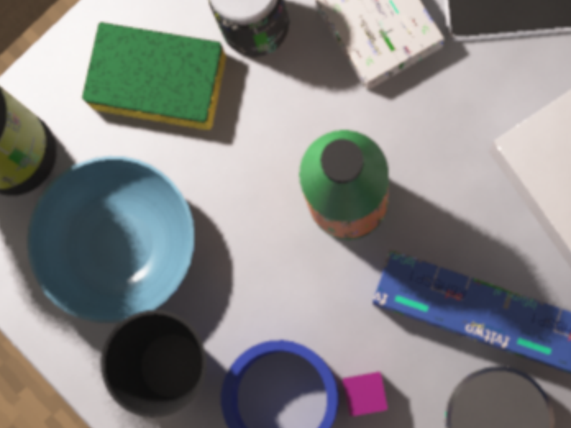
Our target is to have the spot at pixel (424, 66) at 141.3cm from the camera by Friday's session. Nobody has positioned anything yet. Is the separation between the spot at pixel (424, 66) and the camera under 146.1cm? yes
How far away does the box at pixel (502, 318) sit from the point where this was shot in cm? ~101.8cm
